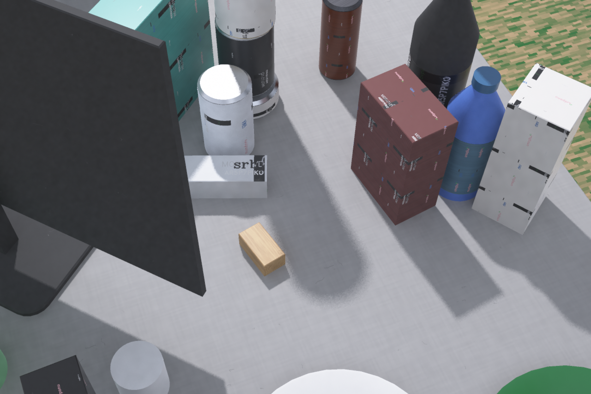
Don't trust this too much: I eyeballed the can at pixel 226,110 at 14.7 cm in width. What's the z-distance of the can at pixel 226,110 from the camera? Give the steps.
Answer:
True size ≈ 6.4 cm
Edge pixels: (200, 111), (252, 109)
Size in the image = √((252 − 200)² + (111 − 109)²) = 52 px
Focal length ≈ 780 px
Depth = focal length × true size / size in the image = 780 × 6.4 / 52 = 96.0 cm
